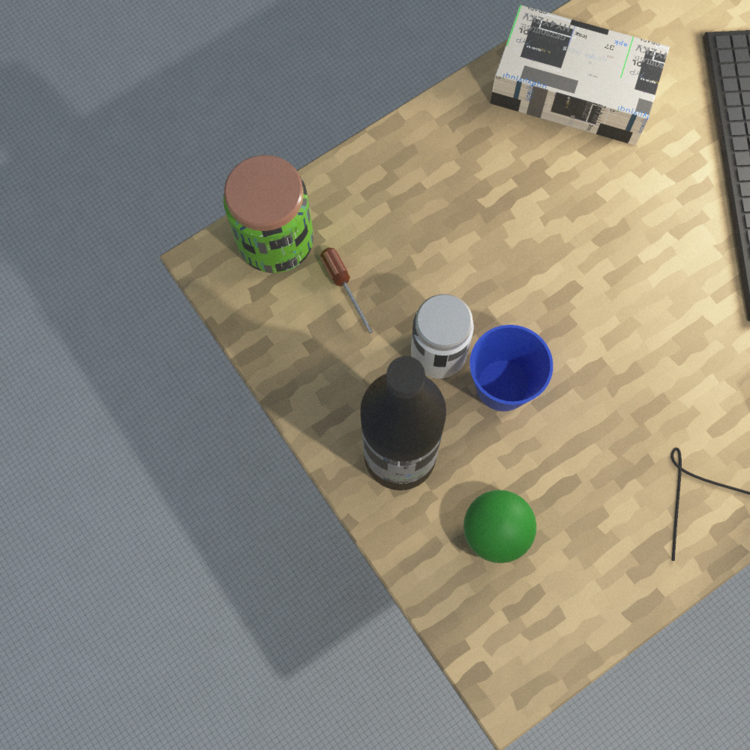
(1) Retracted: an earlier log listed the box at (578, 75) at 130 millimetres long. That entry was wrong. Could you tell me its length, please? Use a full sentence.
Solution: The overall length of the box at (578, 75) works out to 174 millimetres.
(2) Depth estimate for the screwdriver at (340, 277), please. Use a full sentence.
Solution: Seen from the camera, the screwdriver at (340, 277) lies at a depth of 1122 millimetres.
